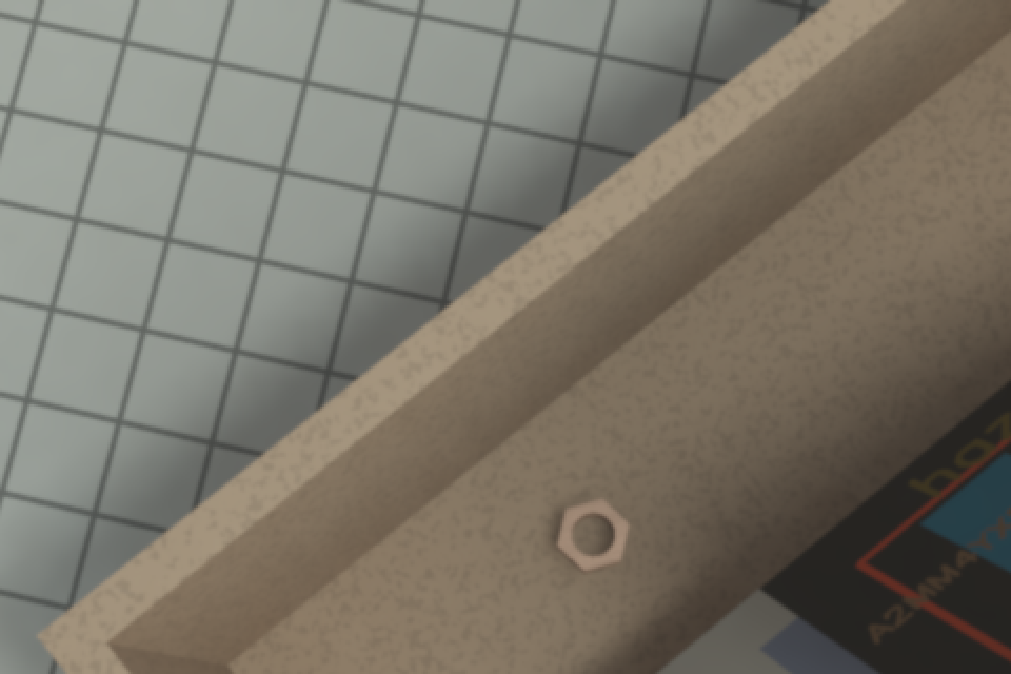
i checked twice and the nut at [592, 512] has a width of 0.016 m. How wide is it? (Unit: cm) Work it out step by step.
Physical span = 1.6 cm (from the question)
There's nothing to calculate: the width is 1.6 cm.
